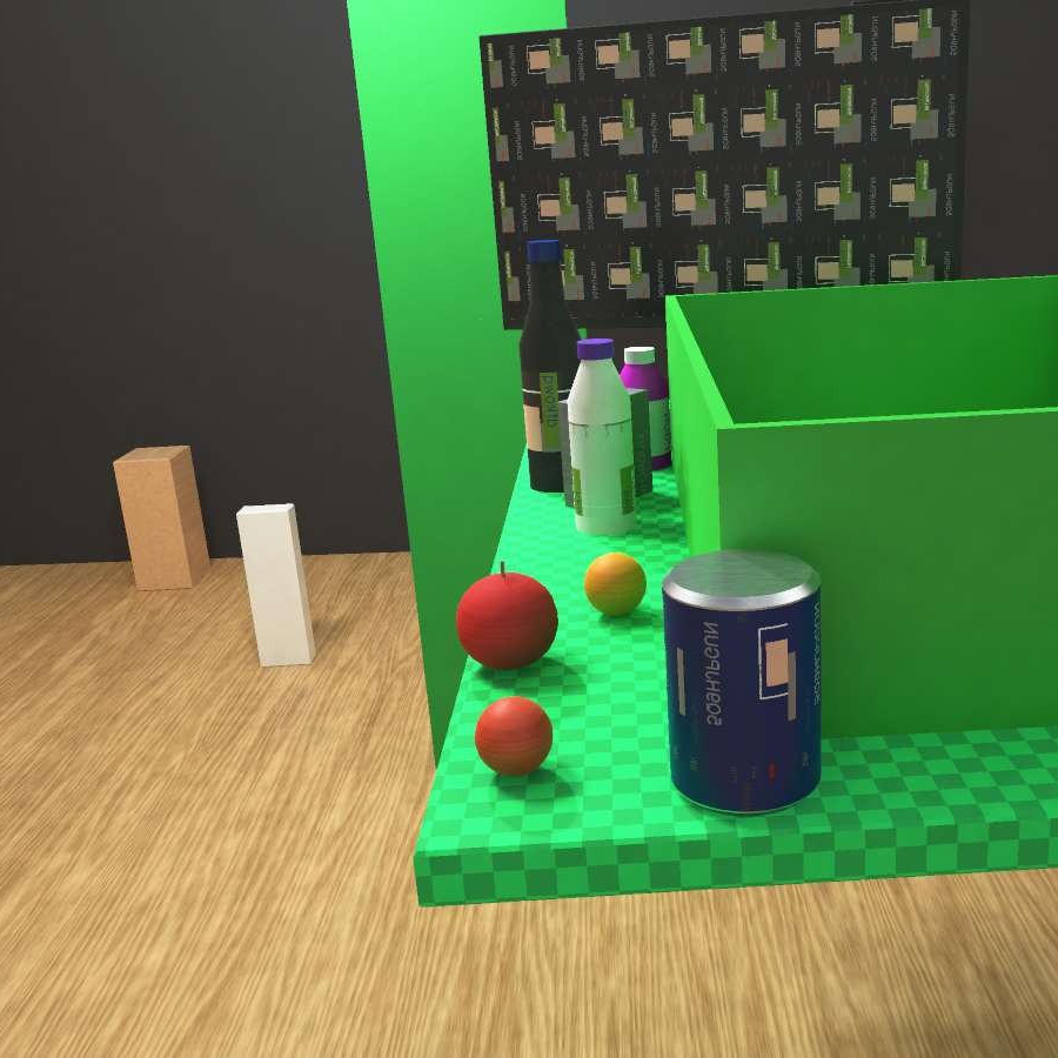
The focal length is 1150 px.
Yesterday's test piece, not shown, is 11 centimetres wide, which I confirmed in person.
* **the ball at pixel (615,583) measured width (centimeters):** 4.1
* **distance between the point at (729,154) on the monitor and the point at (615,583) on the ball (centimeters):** 62.2
